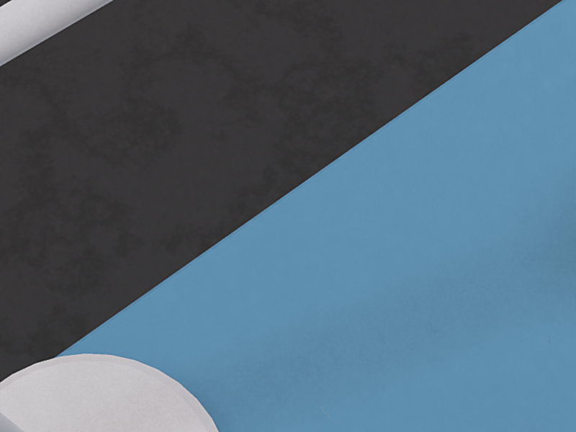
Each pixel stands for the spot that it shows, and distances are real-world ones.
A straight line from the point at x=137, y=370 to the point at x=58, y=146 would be 103.1 cm long.
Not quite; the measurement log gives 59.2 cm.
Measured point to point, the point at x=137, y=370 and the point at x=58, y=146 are 59.2 cm apart.
